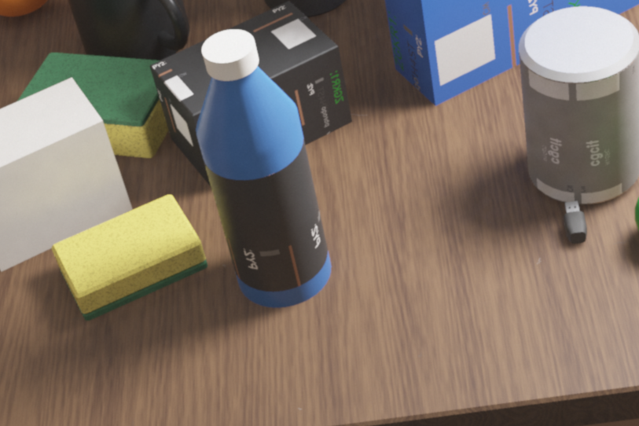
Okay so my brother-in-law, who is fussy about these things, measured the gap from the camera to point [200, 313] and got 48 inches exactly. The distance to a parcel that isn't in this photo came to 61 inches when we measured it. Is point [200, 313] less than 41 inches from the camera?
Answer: no
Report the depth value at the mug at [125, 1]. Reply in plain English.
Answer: The mug at [125, 1] sits 56 inches from the camera.
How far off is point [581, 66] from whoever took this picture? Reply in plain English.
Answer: In camera coordinates, point [581, 66] has a depth of 45 inches.
